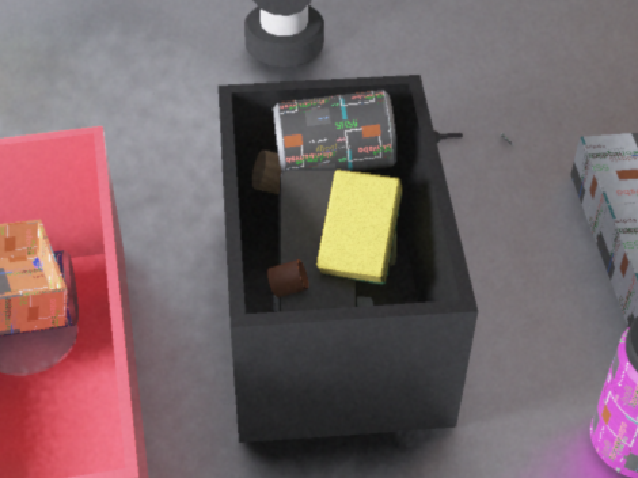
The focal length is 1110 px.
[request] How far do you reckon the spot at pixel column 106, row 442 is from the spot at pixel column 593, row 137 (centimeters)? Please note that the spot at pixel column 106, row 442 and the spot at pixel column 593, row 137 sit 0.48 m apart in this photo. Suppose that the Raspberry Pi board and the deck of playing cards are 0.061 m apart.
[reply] 48 cm
